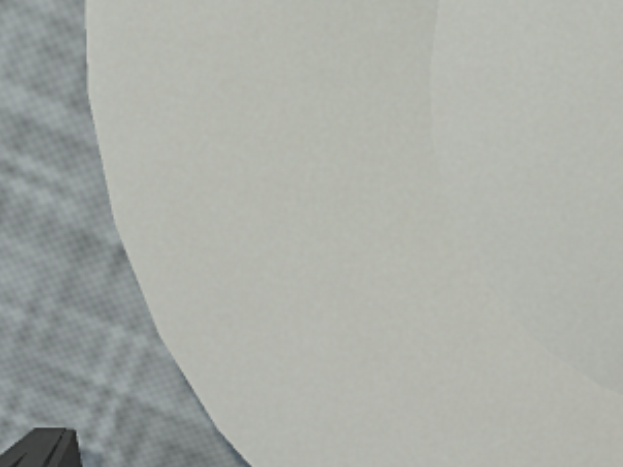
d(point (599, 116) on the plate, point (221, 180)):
5 centimetres
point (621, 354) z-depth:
13 centimetres
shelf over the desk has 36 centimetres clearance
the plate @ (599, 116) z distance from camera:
11 centimetres
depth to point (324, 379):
12 centimetres
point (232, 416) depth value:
12 centimetres
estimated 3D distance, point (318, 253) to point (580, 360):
5 centimetres
